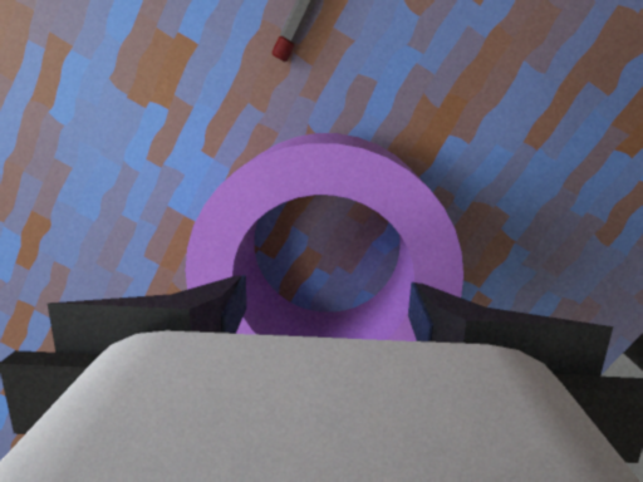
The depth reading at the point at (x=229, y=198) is 174 mm.
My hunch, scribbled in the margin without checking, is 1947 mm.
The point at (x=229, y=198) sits 174 mm from the camera.
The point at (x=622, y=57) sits 195 mm from the camera.
